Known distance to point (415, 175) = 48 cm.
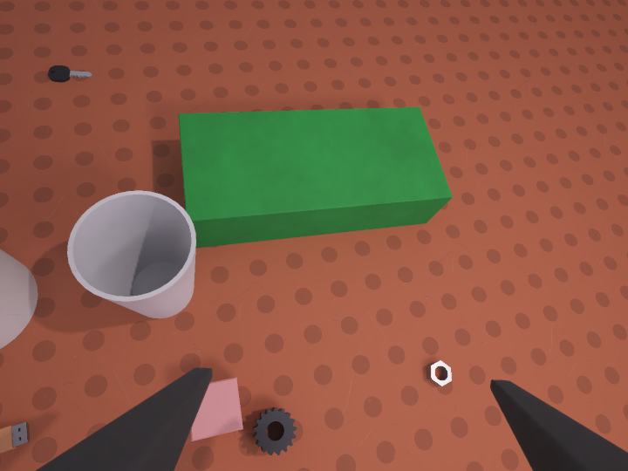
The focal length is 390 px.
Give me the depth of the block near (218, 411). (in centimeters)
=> 36.5
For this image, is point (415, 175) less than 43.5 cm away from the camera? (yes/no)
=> no
